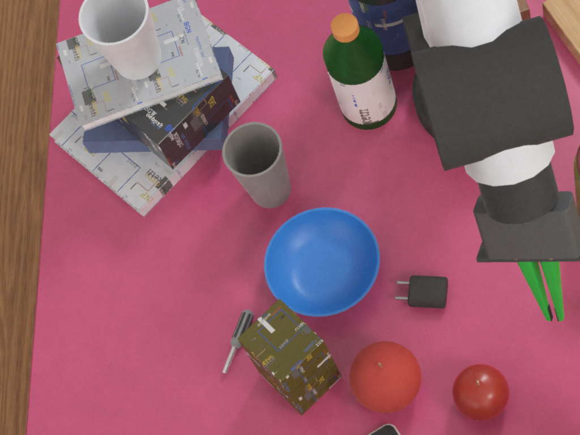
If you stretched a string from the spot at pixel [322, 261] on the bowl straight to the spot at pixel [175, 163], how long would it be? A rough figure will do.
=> ~0.2 m
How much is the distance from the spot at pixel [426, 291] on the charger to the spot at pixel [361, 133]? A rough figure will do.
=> ~0.2 m
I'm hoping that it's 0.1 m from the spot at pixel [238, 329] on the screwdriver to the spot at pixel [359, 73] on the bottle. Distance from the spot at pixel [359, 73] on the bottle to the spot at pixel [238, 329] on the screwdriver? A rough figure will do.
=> ~0.3 m
